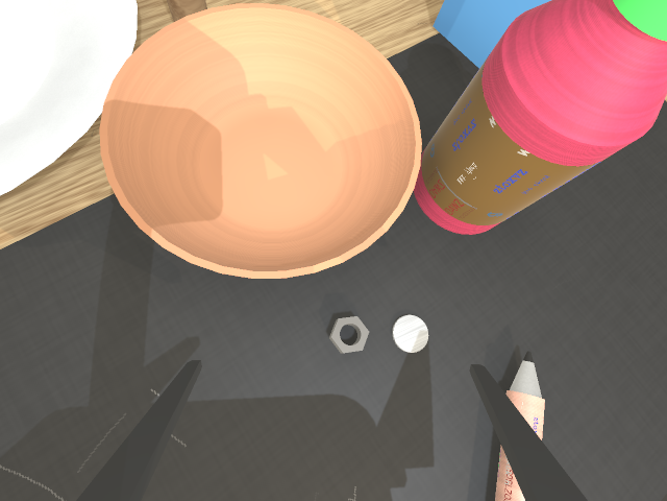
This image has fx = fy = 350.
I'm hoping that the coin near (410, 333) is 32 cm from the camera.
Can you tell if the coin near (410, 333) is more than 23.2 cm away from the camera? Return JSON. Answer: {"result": false}
